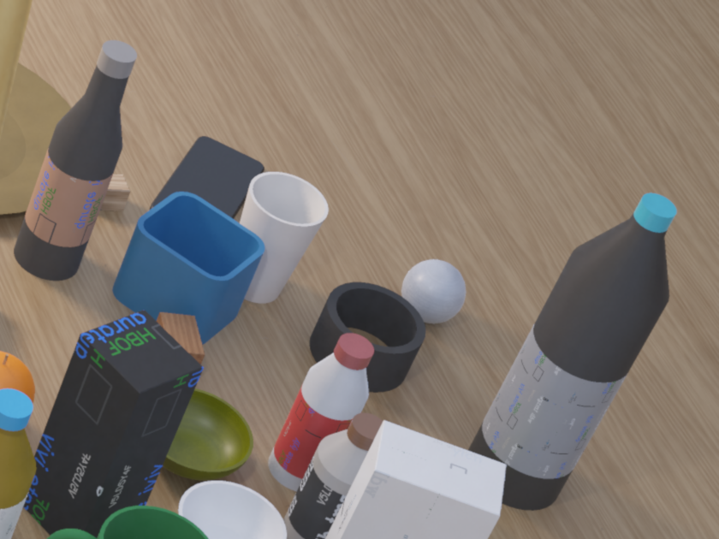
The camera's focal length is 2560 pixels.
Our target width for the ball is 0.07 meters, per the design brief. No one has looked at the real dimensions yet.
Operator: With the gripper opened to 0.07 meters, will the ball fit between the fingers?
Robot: Yes
